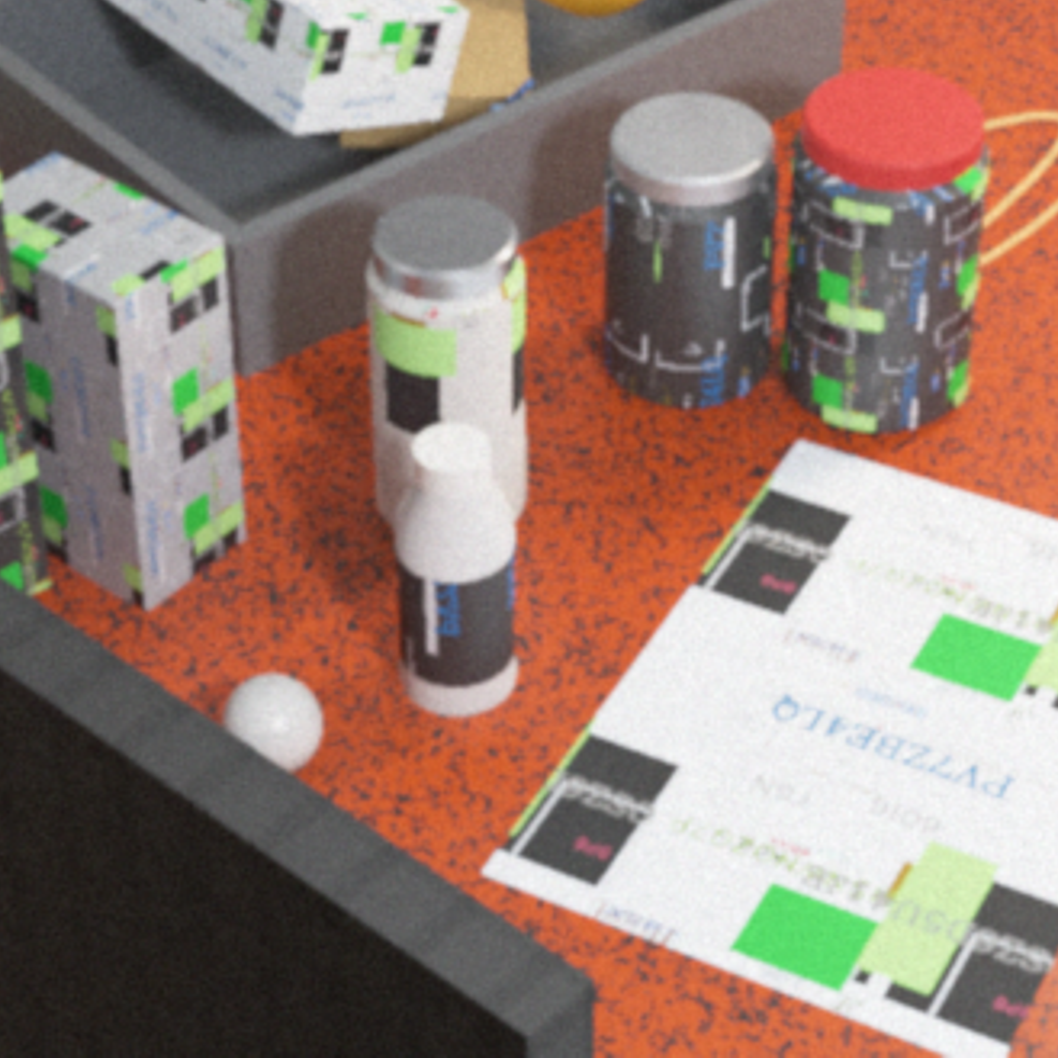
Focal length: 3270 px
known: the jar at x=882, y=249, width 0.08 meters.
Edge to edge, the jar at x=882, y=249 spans 0.08 meters.
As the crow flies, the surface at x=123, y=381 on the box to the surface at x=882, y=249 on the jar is 0.32 meters.
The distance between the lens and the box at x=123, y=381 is 1.27 meters.
